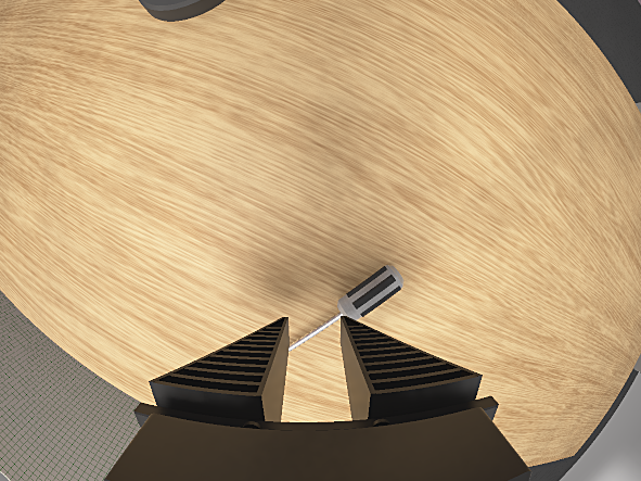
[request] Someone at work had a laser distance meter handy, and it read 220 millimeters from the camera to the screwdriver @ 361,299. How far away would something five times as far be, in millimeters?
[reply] 1100
